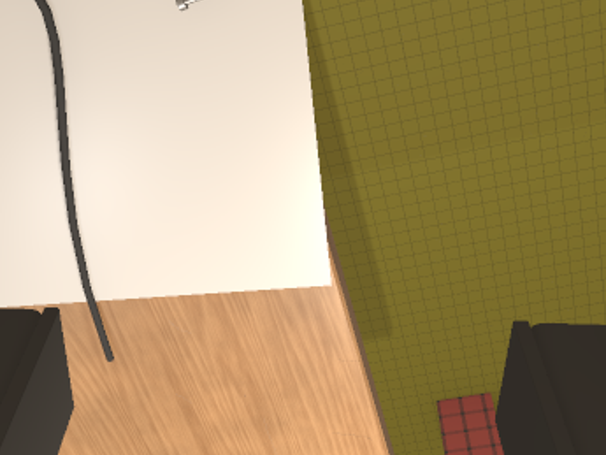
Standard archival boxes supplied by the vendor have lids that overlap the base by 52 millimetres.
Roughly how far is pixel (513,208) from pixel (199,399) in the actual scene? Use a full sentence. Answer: Between pixel (513,208) and pixel (199,399), the distance is 1082 millimetres.
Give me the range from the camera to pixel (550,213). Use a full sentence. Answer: The z-distance from the camera to pixel (550,213) is 1535 millimetres.
